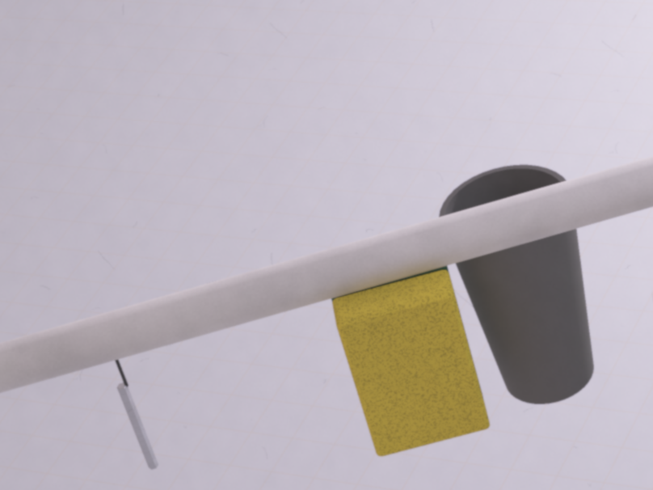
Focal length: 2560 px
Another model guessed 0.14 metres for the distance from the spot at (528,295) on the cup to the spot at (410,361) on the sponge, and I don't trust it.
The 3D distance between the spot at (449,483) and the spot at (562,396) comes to 0.4 metres.
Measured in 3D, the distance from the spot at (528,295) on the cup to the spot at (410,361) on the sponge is 0.07 metres.
